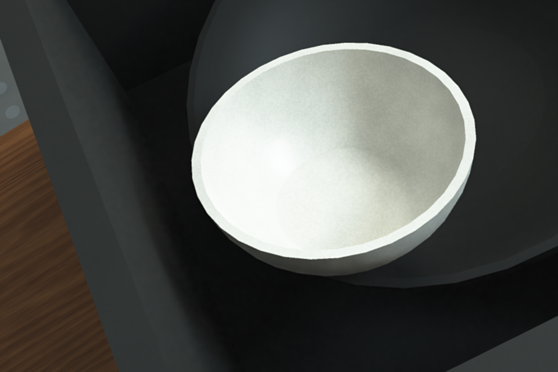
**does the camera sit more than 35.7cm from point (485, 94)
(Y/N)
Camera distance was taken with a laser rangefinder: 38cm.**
Y

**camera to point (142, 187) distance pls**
That's 37.2cm.

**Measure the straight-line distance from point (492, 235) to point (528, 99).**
I get 6.6cm.

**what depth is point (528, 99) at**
That's 37.1cm.

